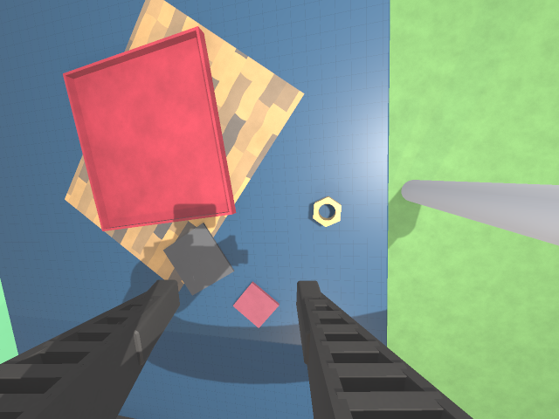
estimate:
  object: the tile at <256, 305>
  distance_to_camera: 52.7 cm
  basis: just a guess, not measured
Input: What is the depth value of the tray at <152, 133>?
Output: 38.1 cm.
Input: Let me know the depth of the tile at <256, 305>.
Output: 38.4 cm.
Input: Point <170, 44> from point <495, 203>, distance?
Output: 62.5 cm.
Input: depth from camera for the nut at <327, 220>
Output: 32.5 cm.
